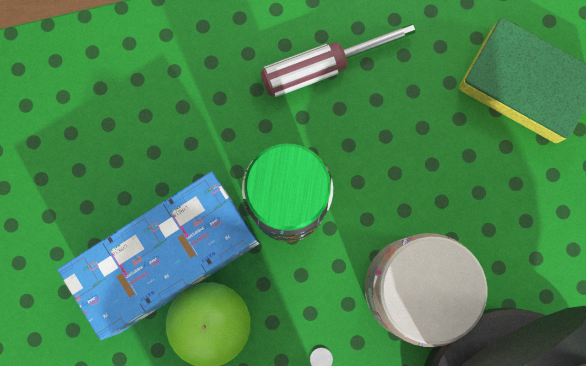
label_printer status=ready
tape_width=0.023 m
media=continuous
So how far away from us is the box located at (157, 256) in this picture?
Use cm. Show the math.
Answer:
Actual span ~ 13.4 cm
Edges: (79, 306), (236, 207)
Span in pixels = sqrt((236 - 79)**2 + (306 - 207)**2) = 186 px
Focal length ~ 840 px
Distance from the camera = focal length * actual span / span in pixels = 840 * 13.4 / 186 = 60.5 cm
